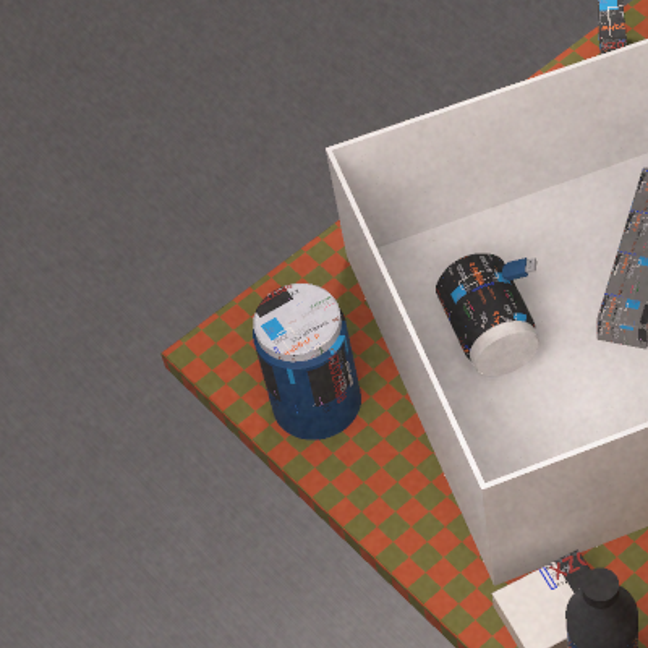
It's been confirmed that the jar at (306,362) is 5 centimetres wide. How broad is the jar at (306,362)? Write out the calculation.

Real size: about 5.0 cm, as given
Answer: 5.0 cm
